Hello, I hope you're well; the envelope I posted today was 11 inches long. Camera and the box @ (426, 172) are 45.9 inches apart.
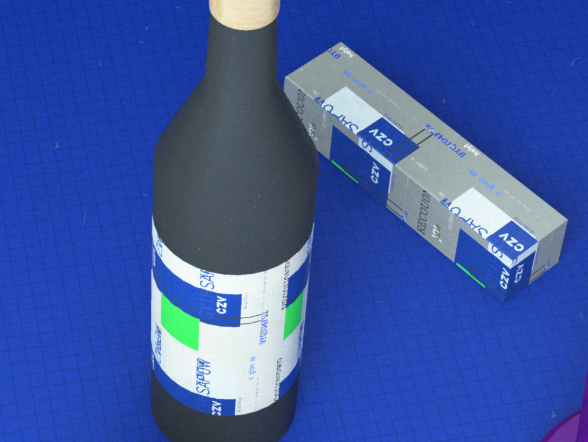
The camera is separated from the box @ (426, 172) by 45.9 inches.
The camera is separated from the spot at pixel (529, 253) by 44.9 inches.
